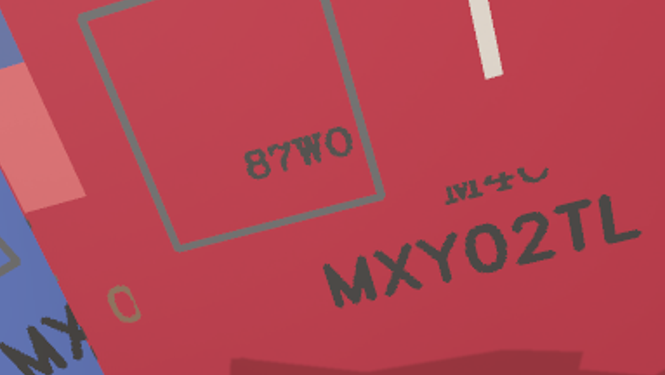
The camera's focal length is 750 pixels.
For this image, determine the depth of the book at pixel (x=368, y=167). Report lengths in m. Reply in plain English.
0.133 meters, roughly.
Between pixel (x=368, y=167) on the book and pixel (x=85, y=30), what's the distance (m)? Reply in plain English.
Somewhere around 0.053 meters.
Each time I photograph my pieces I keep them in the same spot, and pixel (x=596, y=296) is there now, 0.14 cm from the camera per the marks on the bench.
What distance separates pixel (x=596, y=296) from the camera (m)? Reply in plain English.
0.14 cm can't be right. It looks like about 0.144 meters.
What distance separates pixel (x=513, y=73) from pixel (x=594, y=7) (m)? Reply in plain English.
Around 0.016 meters, point to point.
